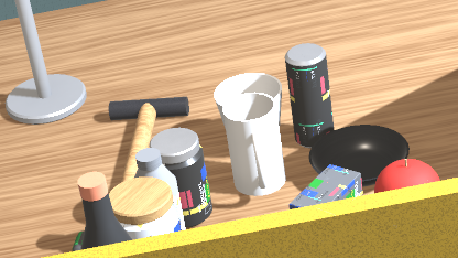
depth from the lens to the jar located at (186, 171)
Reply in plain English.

Its depth is about 1.82 m.

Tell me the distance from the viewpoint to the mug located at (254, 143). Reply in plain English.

I'd say 1.84 m.

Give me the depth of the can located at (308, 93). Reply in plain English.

It's 1.92 m away.

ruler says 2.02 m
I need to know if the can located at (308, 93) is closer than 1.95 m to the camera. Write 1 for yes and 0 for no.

0

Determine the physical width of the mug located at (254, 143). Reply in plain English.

0.07 m

